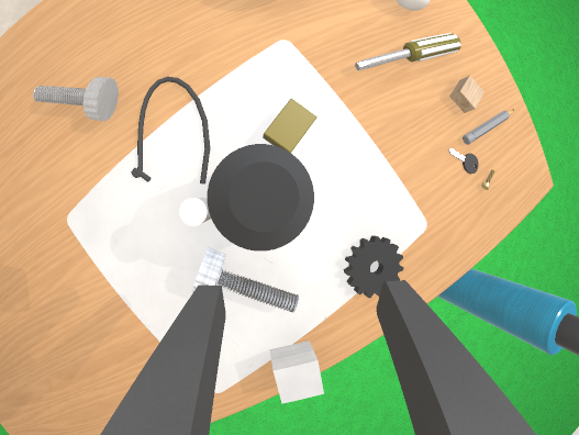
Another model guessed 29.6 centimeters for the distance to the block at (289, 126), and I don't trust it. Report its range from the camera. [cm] 22.9 centimeters or so.
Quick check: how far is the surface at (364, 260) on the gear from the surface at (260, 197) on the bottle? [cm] About 15.5 centimeters, straight-line.
